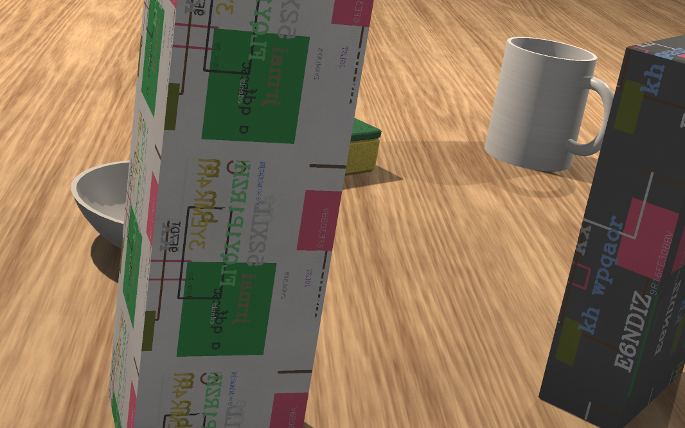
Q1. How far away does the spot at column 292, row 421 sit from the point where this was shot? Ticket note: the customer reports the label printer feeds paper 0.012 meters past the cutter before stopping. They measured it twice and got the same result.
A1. 0.417 meters

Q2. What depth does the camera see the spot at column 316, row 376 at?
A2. 0.505 meters

